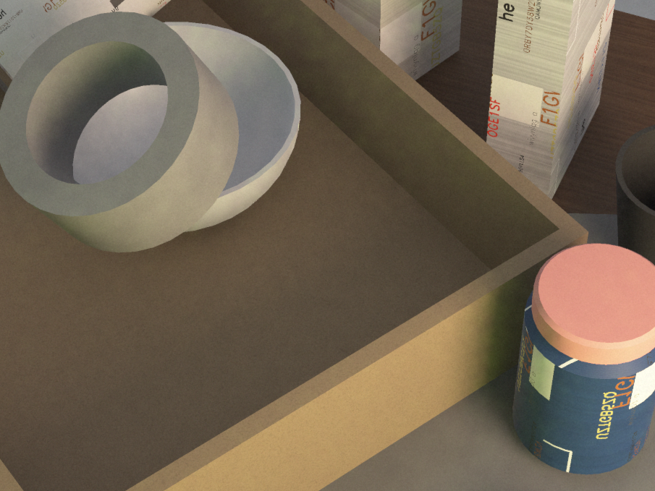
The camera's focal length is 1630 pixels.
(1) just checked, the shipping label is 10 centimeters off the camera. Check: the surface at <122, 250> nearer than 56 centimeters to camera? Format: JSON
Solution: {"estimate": false}
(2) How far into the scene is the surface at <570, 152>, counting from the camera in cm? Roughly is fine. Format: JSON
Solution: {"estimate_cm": 91}
